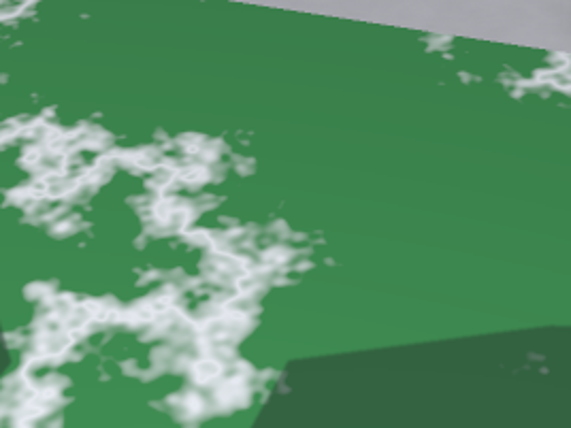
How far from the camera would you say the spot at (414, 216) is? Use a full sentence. Seen from the camera, the spot at (414, 216) lies at a depth of 24.1 cm.
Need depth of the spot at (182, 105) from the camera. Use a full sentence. The range from the camera to the spot at (182, 105) is 27.8 cm.
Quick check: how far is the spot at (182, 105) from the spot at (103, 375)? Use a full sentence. The vector from the spot at (182, 105) to the spot at (103, 375) has a length of 9 cm.
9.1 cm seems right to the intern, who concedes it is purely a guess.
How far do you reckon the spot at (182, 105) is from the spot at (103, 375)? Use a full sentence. As the crow flies, the spot at (182, 105) to the spot at (103, 375) is 9 cm.
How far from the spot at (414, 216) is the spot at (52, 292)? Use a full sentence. In the real scene, the spot at (52, 292) and the spot at (414, 216) are separated by 8 cm, point to point.
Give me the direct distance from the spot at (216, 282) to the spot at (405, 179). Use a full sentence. In the real scene, the spot at (216, 282) and the spot at (405, 179) are separated by 5.2 cm, point to point.
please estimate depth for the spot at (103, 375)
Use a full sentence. The z-distance from the camera to the spot at (103, 375) is 21 cm.
